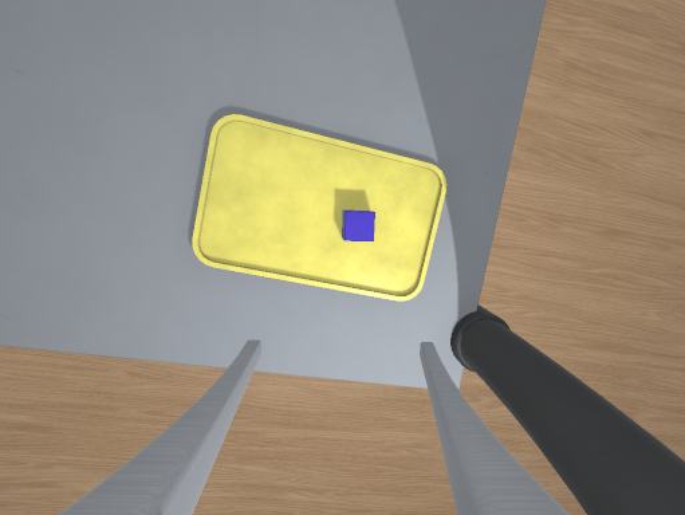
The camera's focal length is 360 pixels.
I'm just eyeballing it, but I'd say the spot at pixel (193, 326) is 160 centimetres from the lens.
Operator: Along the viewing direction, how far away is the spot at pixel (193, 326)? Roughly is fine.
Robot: About 49 centimetres from the camera.
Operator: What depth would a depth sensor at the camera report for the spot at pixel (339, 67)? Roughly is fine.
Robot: About 46 centimetres from the camera.
